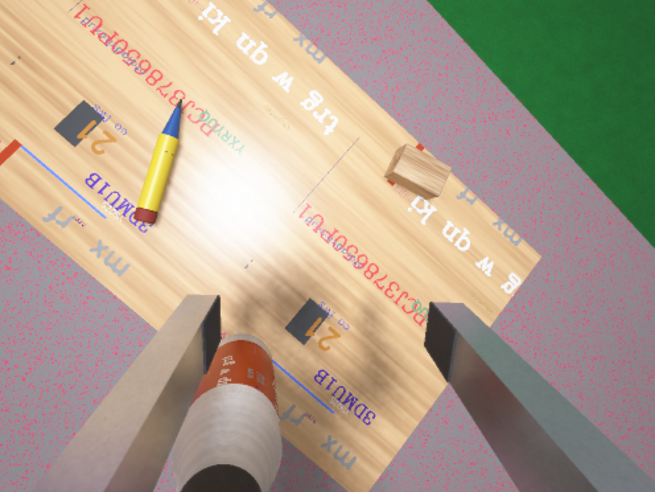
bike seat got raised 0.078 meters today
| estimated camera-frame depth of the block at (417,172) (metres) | 0.233 |
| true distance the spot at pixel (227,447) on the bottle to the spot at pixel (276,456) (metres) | 0.027 |
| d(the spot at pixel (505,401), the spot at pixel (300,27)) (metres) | 0.267 |
